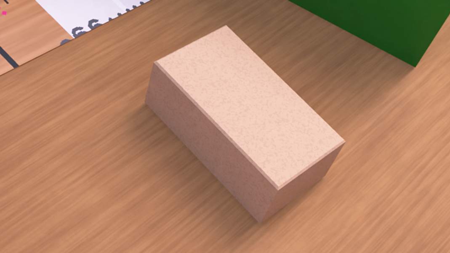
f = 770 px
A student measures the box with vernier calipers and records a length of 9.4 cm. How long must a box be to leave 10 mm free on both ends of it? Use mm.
It works out to 114 mm.
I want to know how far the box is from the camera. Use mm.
That's 365 mm.
